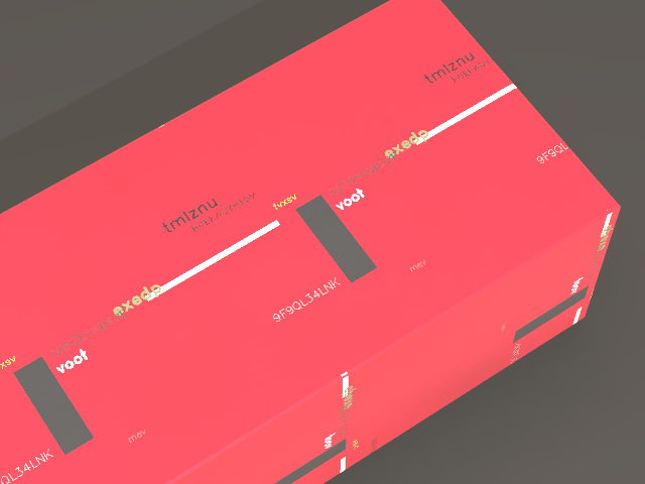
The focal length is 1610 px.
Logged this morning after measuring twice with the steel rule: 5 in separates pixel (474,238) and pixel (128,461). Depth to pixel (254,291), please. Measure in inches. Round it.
19 in
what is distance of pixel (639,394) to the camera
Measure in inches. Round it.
22 in
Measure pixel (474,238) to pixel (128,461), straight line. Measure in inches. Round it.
5 in
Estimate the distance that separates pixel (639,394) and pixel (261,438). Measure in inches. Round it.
6 in
